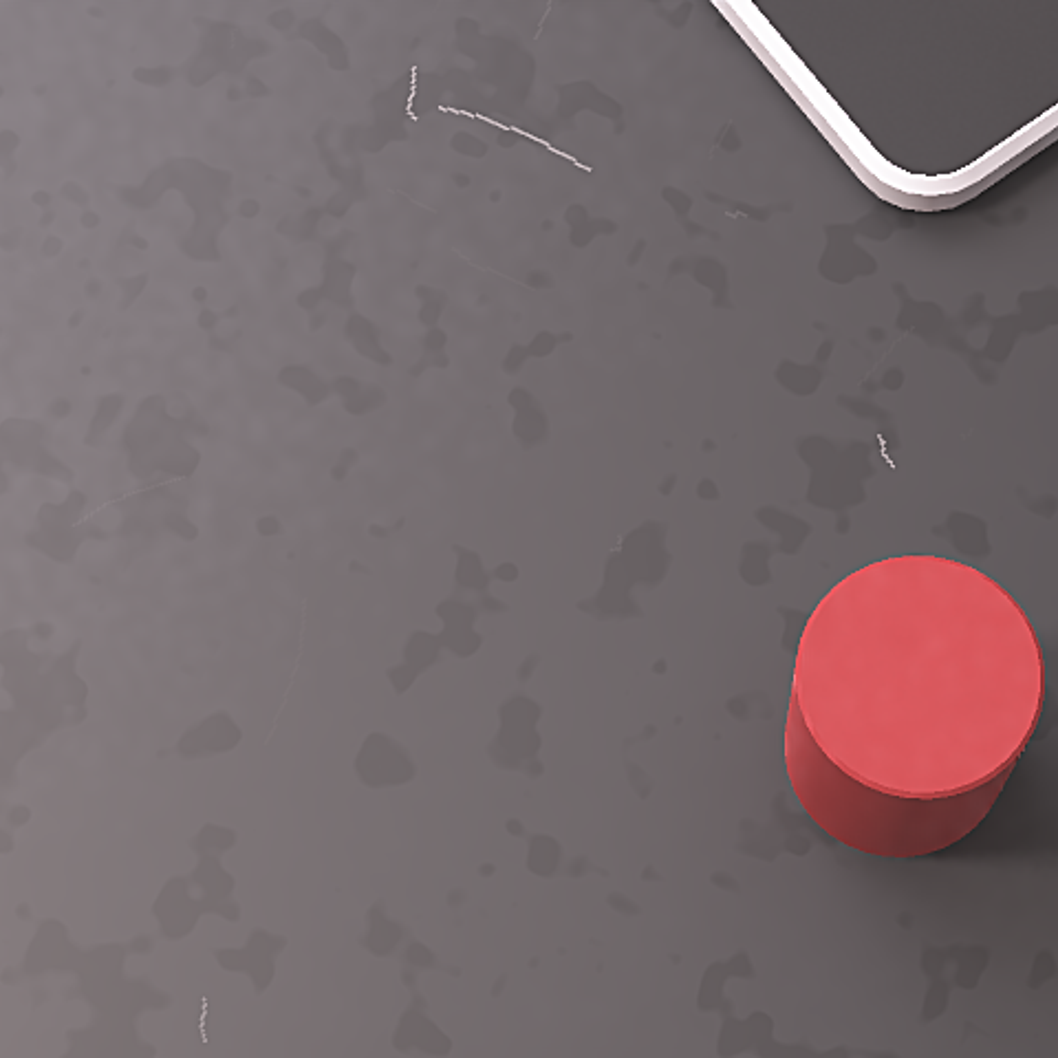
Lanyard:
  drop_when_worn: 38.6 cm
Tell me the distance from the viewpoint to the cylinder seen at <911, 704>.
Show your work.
Real span ≈ 2.7 cm
Endpoints: (791, 687), (1033, 727)
Span in the image = √((1033 - 791)² + (727 - 687)²) = 245 px
Focal length ≈ 2590 px
Depth = focal length × real span / span in the image = 2590 × 2.7 / 245 = 28.5 cm
